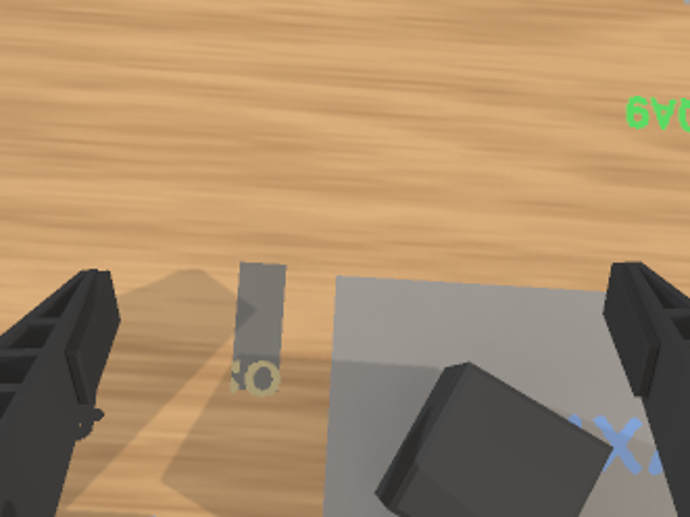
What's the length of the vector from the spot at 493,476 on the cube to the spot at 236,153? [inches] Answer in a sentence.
The spot at 493,476 on the cube and the spot at 236,153 are 3.7 inches apart.
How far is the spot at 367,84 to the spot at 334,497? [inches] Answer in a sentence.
The vector from the spot at 367,84 to the spot at 334,497 has a length of 3.8 inches.
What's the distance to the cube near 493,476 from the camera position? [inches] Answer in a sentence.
The camera sees the cube near 493,476 at a depth of 6.4 inches.
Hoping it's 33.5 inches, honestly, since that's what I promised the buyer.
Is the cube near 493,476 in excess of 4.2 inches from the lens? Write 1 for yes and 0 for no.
1
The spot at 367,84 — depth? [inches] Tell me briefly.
The scene depth at the spot at 367,84 is 8.2 inches.
